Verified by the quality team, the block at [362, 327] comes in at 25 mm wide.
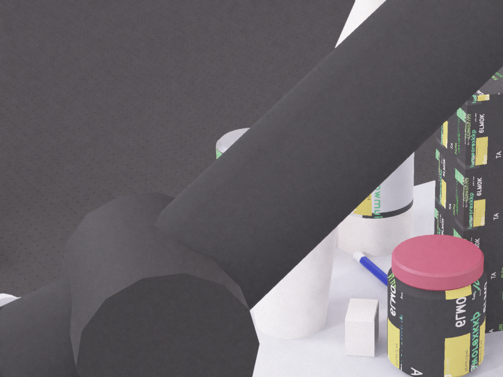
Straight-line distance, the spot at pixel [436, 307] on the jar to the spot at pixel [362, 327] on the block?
From the spot at pixel [436, 307] on the jar to the spot at pixel [362, 327] on the block it is 77 mm.
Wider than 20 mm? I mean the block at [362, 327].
yes
